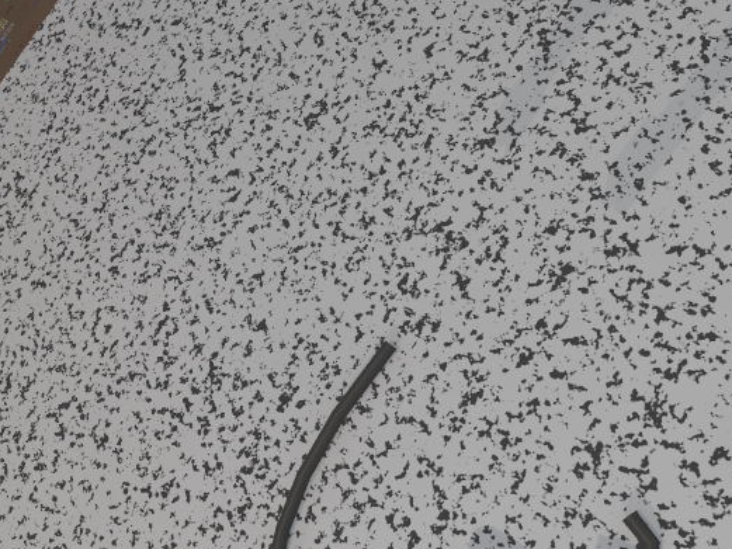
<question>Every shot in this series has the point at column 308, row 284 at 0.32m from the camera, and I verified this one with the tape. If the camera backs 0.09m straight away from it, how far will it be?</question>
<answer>0.41m</answer>
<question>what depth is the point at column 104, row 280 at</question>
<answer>roughly 0.363m</answer>
